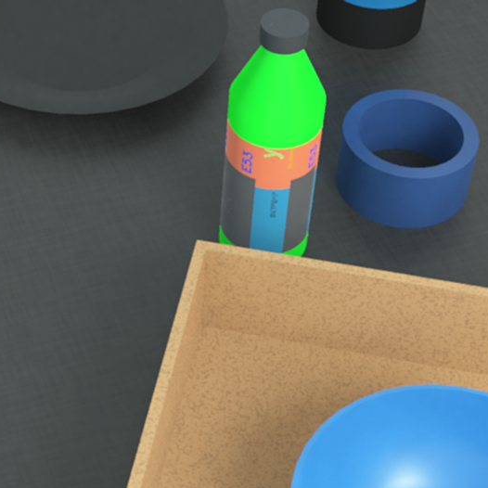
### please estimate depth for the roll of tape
107.5 cm

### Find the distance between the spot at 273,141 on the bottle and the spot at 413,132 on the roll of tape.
20.2 cm

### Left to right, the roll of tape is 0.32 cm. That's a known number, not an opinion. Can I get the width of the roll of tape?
That 0.32 cm doesn't fit this picture. I'd estimate 9.4 cm.

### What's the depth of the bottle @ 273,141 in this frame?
91.3 cm

